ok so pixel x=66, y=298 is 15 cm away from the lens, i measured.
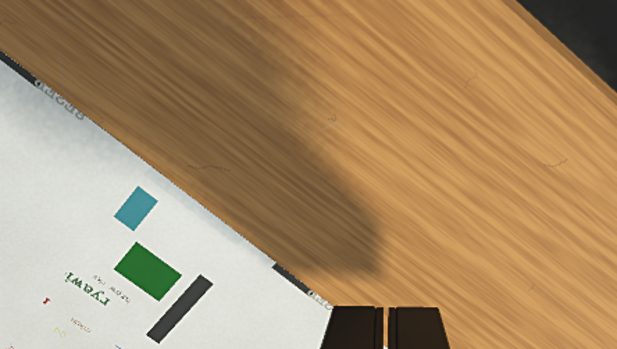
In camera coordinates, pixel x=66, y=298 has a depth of 15 cm.
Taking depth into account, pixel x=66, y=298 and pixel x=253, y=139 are 6 cm apart.
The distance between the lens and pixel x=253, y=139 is 13 cm.
